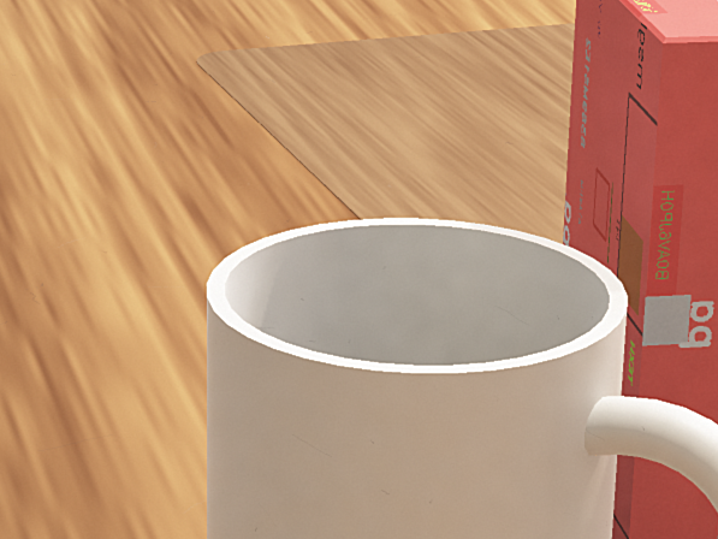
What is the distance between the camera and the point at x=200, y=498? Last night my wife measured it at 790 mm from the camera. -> 790 mm.
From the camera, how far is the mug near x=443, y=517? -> Approximately 598 mm.
